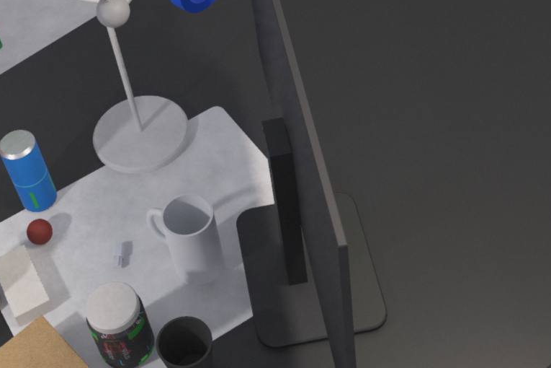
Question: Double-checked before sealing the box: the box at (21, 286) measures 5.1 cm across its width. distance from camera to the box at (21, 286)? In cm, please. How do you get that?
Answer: Actual size ≈ 5.1 cm (from the question)
Edge pixels: (4, 294), (38, 277)
Size in the image = √((38 - 4)² + (294 - 277)²) = 38 px
Focal length ≈ 1000 px
Depth = focal length × actual size / size in the image = 1000 × 5.1 / 38 = 134.2 cm
